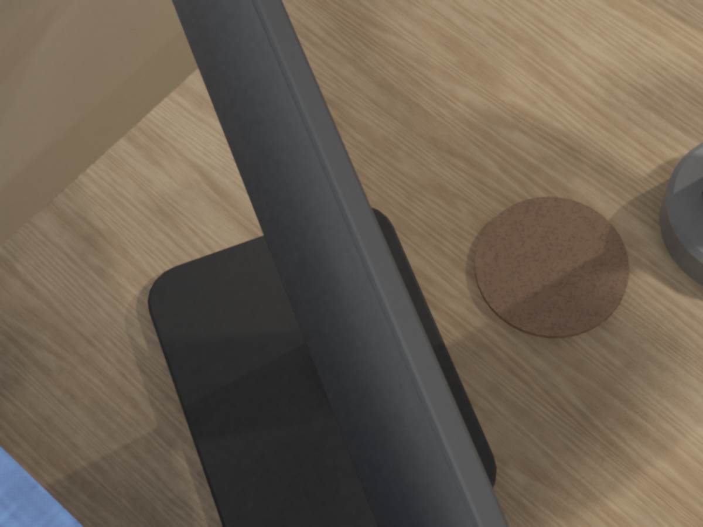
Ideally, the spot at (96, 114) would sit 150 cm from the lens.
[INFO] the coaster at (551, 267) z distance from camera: 92.5 cm.
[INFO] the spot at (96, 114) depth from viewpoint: 113.6 cm.
